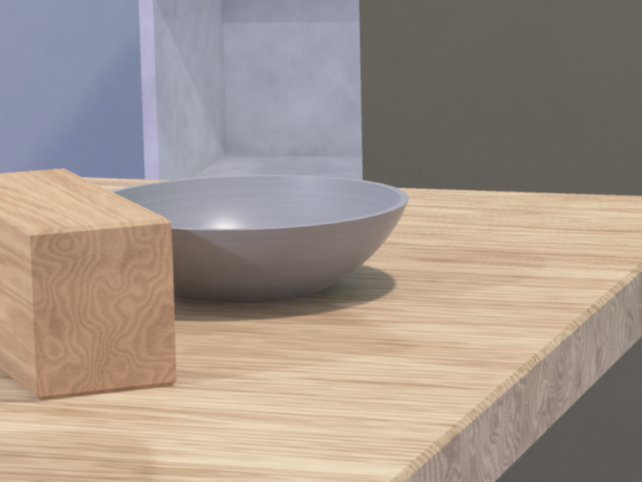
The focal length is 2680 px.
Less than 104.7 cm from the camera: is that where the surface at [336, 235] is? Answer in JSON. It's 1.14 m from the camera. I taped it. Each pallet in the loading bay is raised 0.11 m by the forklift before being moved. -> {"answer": false}
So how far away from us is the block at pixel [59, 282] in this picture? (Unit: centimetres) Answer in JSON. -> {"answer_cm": 99.7}
